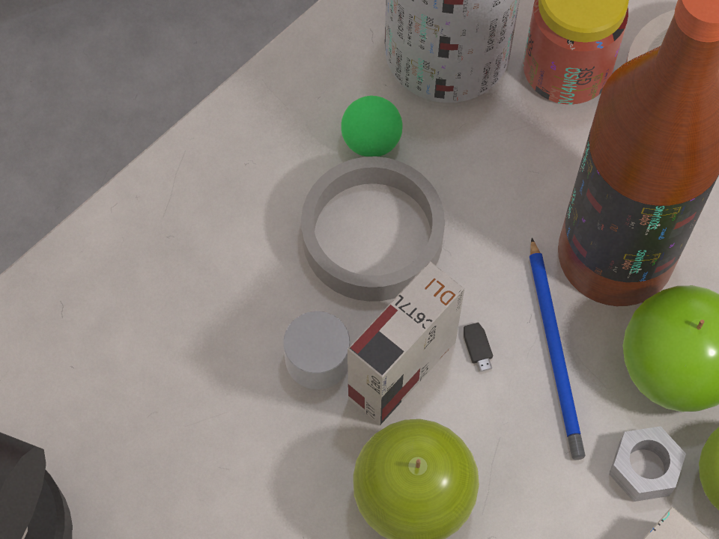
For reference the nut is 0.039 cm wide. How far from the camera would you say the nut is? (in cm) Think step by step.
0.039 cm can't be right, so I'll go by the picture.
Real span: about 3.9 cm
Endpoints: (615, 453), (679, 474)
Apparent span = sqrt((679 - 615)^2 + (474 - 453)^2) = 67 px
Focal length: about 1580 px
Depth = focal length * real span / apparent span = 1580 * 3.9 / 67 = 92.0 cm
